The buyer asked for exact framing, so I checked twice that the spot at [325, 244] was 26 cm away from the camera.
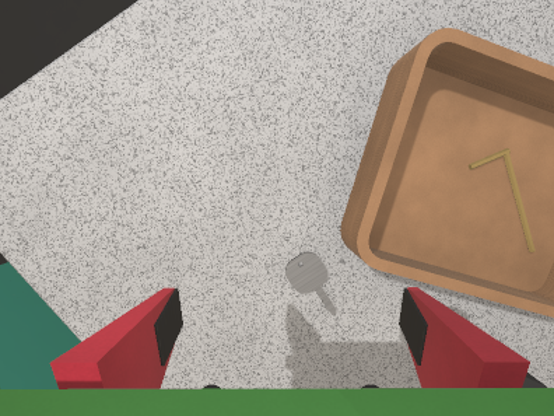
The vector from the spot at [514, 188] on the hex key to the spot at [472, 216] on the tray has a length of 3.6 cm.
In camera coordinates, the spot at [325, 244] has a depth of 26 cm.
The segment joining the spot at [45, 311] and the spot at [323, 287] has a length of 72.4 cm.
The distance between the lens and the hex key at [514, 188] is 25.6 cm.
